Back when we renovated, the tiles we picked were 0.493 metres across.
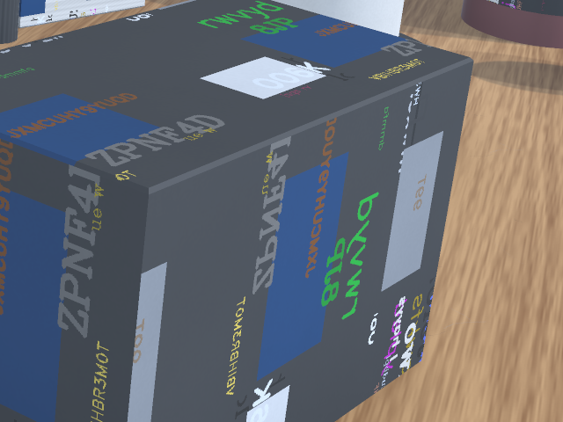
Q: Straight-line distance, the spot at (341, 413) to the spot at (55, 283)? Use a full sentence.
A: The segment joining the spot at (341, 413) and the spot at (55, 283) has a length of 0.106 metres.
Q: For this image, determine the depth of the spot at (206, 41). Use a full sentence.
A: Seen from the camera, the spot at (206, 41) lies at a depth of 0.364 metres.
